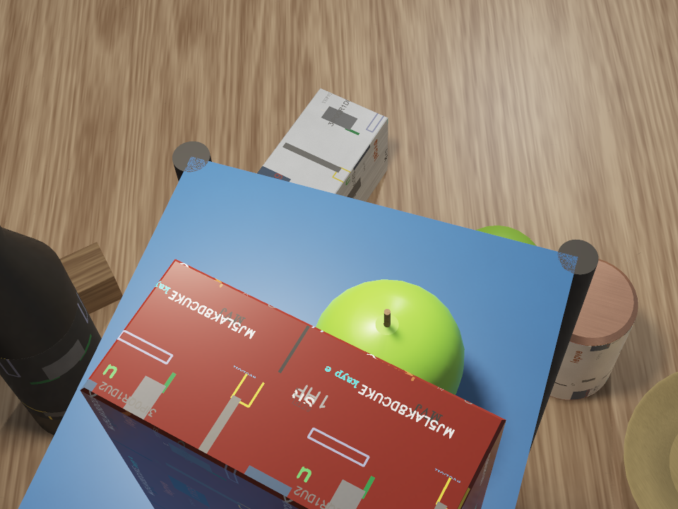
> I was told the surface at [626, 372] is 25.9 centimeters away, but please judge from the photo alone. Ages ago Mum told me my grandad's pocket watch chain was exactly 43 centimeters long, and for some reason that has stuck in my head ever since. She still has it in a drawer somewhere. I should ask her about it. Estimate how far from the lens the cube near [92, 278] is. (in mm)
866 mm.
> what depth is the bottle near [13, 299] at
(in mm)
Maybe 663 mm.
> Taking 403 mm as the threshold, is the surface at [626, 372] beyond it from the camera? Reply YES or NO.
YES
